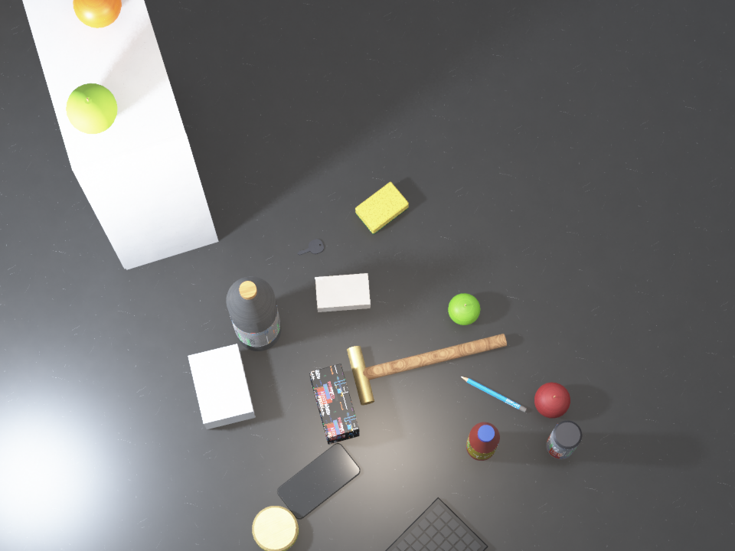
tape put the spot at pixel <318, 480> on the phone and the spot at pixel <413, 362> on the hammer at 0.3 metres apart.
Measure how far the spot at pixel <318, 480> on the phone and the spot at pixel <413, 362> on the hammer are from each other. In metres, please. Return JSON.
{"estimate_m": 0.3}
